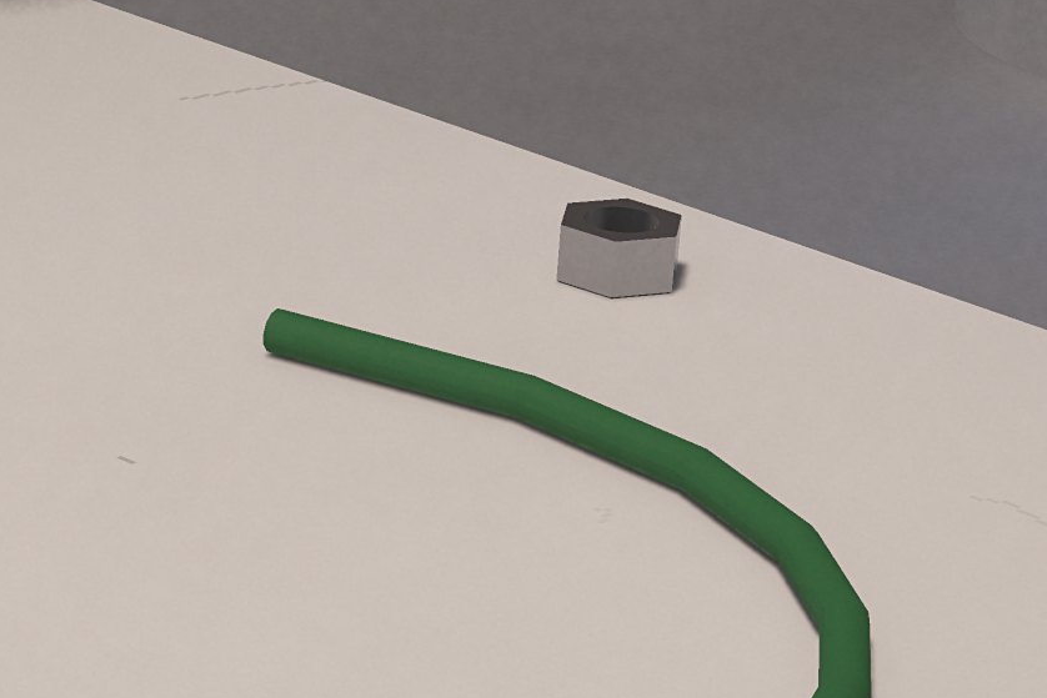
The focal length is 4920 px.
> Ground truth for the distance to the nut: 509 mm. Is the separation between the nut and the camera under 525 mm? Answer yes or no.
Yes
